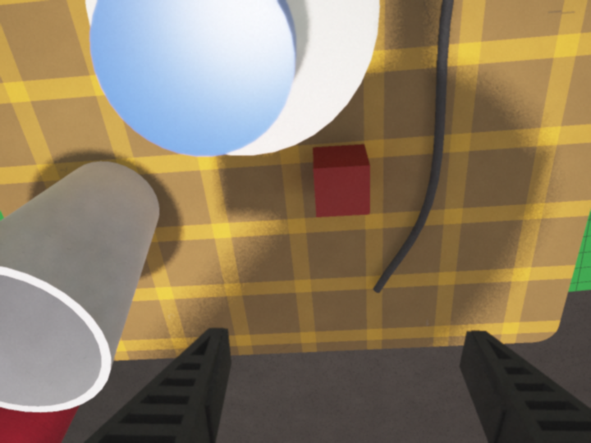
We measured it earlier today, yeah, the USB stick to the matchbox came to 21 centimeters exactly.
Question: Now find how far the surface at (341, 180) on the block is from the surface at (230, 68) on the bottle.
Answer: 13.7 centimeters.

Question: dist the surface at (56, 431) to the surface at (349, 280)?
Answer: 38.2 centimeters.

